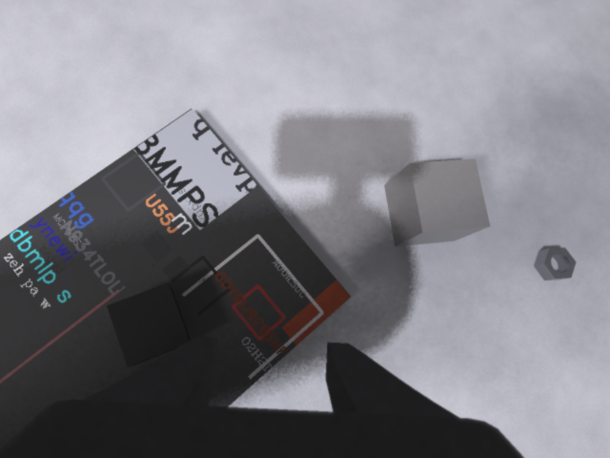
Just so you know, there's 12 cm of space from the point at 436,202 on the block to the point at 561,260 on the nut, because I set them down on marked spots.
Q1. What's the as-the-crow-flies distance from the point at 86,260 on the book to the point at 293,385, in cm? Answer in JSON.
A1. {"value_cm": 14.8}

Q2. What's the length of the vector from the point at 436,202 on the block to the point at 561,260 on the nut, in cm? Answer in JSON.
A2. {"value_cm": 12}

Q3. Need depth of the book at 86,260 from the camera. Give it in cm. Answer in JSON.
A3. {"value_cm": 28.3}

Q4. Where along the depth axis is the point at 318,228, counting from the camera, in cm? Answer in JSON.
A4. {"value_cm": 33.3}

